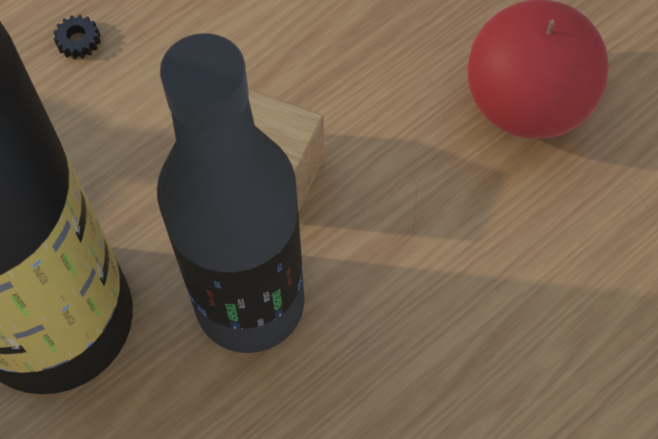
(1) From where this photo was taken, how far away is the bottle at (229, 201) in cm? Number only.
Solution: 43
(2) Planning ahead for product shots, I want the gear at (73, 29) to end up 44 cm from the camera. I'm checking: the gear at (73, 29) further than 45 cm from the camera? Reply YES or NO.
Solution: YES
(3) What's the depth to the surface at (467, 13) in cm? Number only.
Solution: 67
